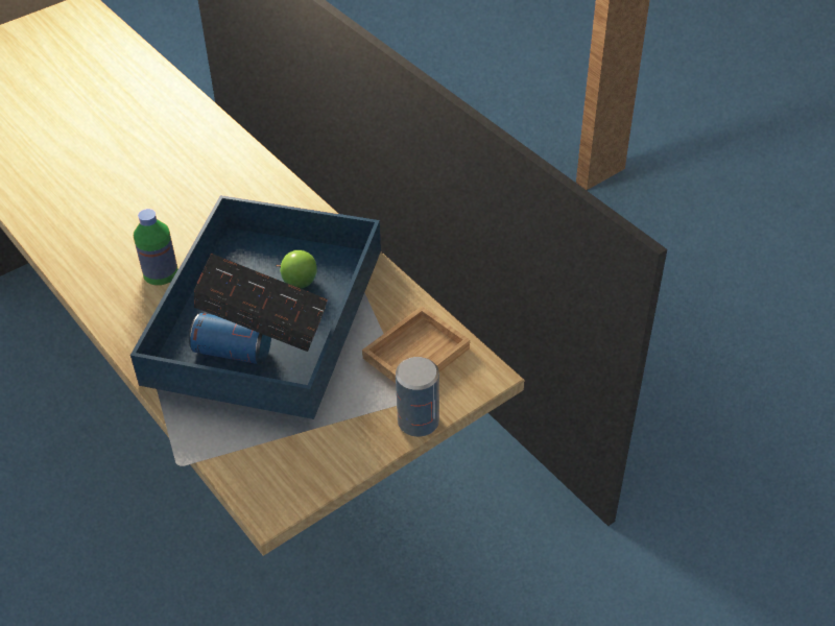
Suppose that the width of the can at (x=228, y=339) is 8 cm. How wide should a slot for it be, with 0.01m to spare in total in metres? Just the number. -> 0.09
